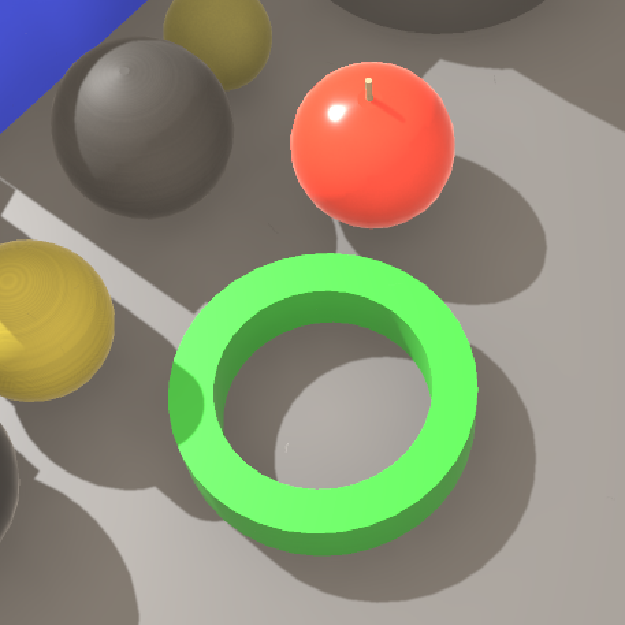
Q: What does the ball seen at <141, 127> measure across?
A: roughly 6.4 cm
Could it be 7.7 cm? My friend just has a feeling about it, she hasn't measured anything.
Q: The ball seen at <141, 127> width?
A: Around 6.4 cm across.
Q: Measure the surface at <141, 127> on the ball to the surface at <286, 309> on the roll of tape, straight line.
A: ~8.1 cm
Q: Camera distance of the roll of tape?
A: About 47.7 cm.
